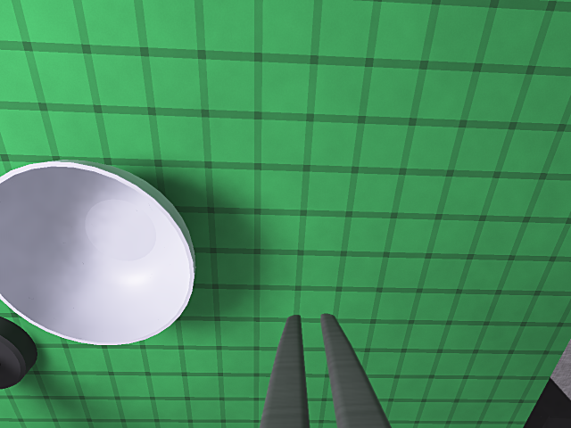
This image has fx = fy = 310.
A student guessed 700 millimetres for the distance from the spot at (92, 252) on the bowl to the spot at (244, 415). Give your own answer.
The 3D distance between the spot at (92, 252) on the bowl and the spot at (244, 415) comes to 265 millimetres.
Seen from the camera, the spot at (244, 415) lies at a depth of 386 millimetres.
